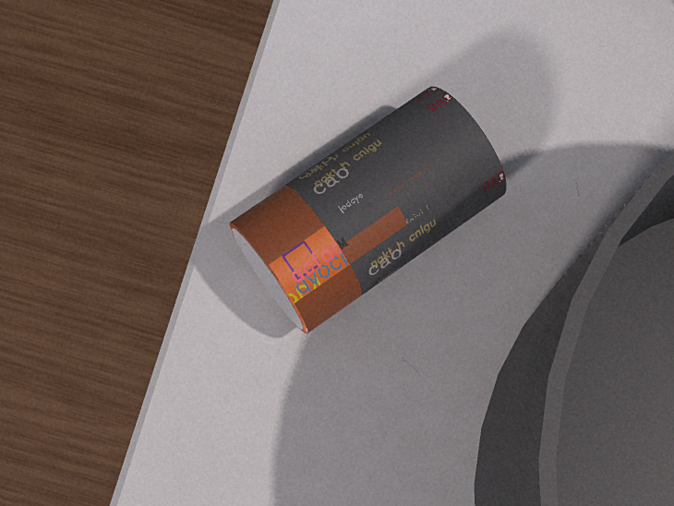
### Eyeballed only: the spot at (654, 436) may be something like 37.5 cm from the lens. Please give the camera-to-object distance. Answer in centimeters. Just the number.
30.9

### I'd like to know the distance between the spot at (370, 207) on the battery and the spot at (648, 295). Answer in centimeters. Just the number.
8

